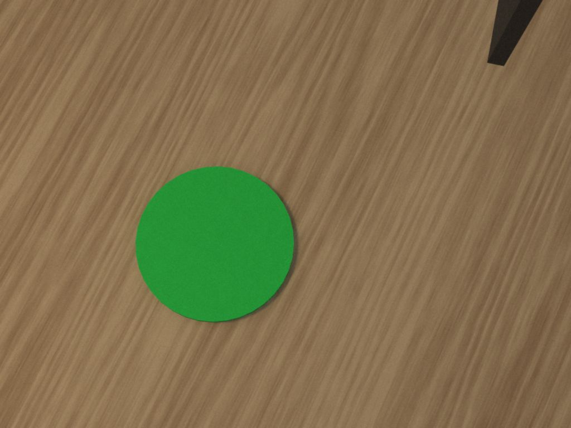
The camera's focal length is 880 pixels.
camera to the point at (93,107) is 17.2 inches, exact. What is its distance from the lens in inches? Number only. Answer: 17.2
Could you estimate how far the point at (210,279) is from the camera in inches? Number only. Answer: 16.2
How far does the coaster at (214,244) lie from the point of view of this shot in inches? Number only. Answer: 16.4
